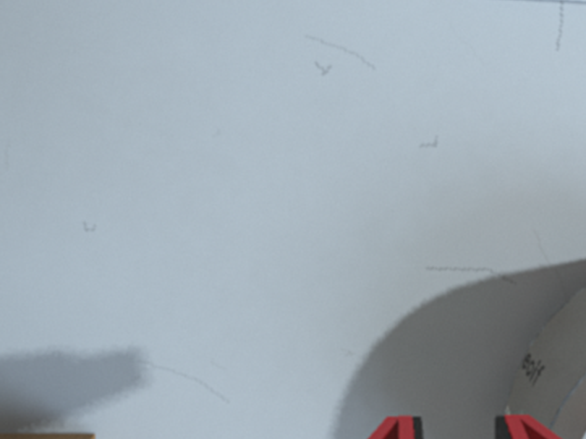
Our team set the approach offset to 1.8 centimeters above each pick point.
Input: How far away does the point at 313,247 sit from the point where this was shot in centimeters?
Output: 15.5
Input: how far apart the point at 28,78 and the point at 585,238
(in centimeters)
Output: 12.3
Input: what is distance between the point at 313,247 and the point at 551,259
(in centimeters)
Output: 5.3
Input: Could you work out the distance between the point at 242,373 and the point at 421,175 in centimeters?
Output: 6.1
